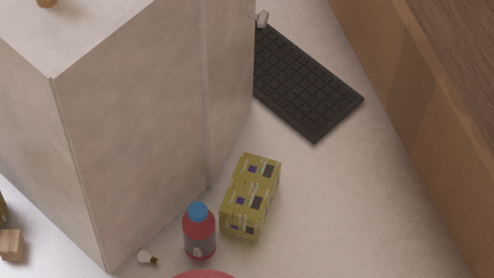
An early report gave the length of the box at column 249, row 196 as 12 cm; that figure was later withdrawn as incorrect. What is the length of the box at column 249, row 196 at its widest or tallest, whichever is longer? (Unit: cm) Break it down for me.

Distance ≈ 150.6 cm
Edges: (235, 235), (263, 157)
Size in the image = √((263 - 235)² + (235 - 157)²) = 83 px
Focal length ≈ 920 px
Actual size = distance × size in the image / focal length = 150.6 × 83 / 920 = 13.6 cm
